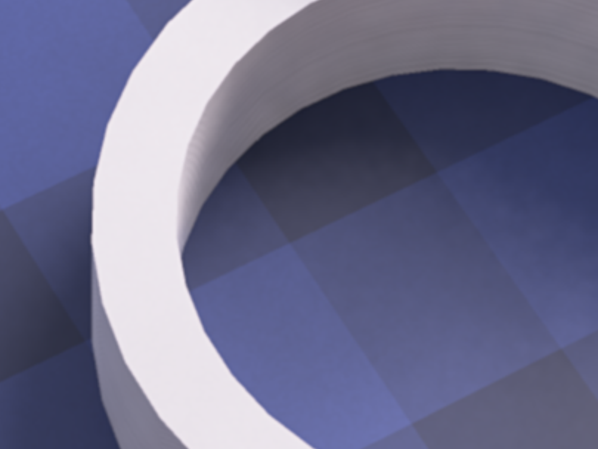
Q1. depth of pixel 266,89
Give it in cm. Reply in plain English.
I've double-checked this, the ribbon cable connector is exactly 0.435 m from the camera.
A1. 45.7 centimeters from the camera.

